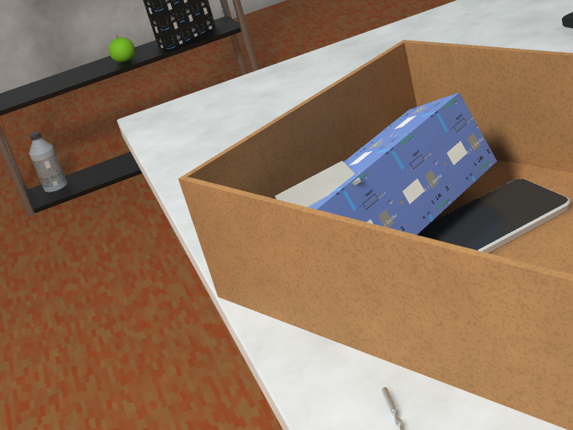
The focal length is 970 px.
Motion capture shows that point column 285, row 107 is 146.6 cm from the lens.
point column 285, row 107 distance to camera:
146.6 cm.
